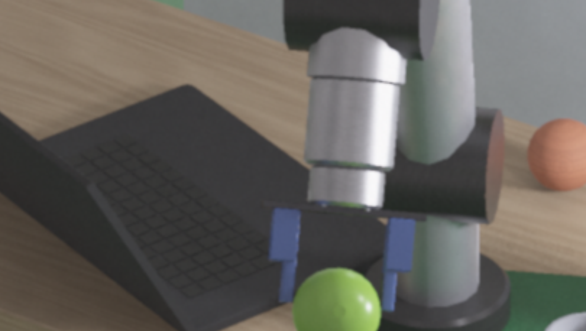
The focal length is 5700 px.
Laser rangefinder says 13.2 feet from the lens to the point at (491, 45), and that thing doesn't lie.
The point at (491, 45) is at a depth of 13.2 feet.
